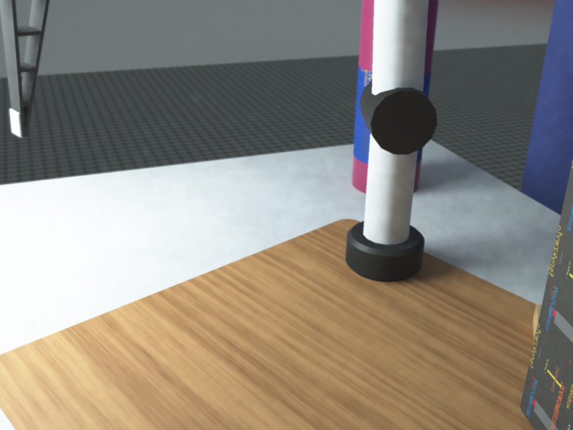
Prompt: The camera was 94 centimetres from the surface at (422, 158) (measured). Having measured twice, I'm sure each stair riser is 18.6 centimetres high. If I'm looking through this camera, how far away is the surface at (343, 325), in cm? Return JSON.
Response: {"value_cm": 56.6}

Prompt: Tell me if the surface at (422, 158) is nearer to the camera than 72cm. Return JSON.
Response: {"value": false}

